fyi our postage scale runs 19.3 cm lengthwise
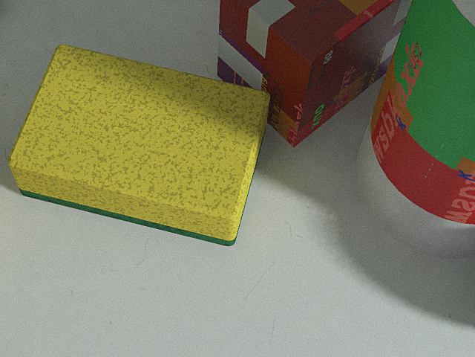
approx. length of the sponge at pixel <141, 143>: 10.8 cm
